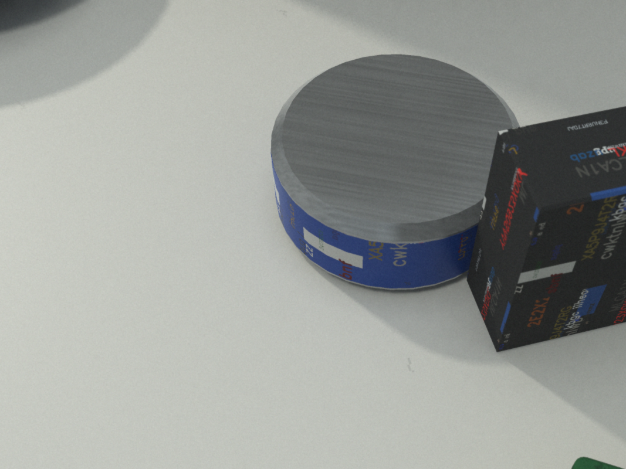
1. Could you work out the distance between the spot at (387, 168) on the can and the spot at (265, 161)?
66 mm
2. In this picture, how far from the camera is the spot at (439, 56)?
346 mm
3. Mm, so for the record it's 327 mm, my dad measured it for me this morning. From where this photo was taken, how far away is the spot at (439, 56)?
327 mm
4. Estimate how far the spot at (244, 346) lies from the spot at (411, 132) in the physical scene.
84 mm
